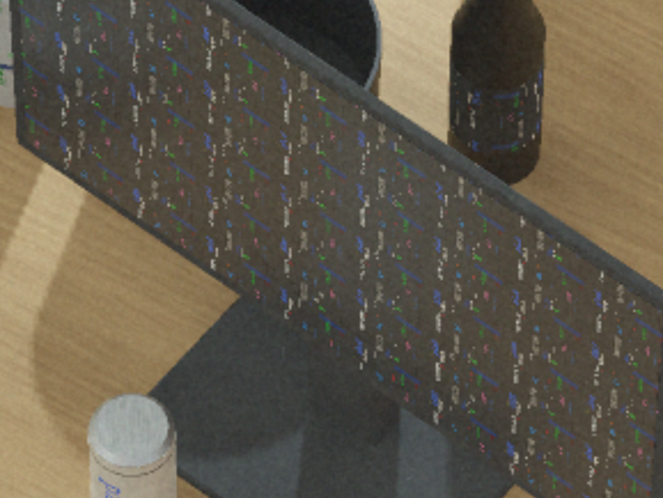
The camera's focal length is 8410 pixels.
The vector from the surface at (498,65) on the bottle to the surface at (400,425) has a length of 24 centimeters.
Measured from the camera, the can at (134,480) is 515 centimeters away.
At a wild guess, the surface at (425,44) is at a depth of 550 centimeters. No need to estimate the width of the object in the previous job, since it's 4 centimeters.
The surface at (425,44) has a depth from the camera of 546 centimeters.
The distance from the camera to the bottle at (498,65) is 528 centimeters.
